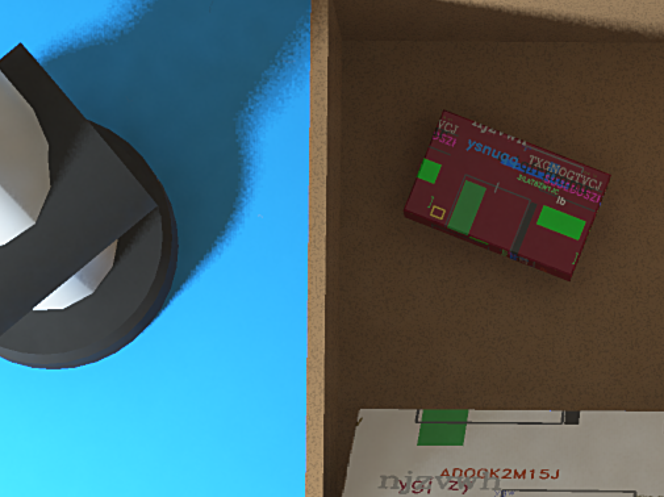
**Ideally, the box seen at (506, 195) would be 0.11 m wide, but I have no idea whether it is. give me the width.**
Looks like 0.05 m.

